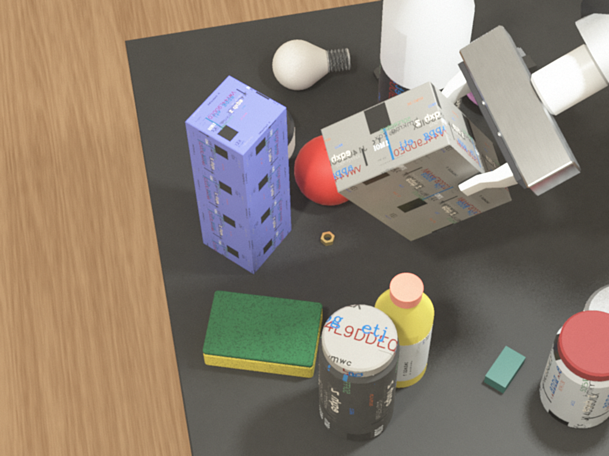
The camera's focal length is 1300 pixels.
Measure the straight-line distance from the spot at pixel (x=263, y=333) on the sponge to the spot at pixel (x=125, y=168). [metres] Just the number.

1.116

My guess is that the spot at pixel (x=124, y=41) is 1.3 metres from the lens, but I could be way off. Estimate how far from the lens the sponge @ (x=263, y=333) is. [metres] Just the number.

1.294

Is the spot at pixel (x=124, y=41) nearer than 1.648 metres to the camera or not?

no

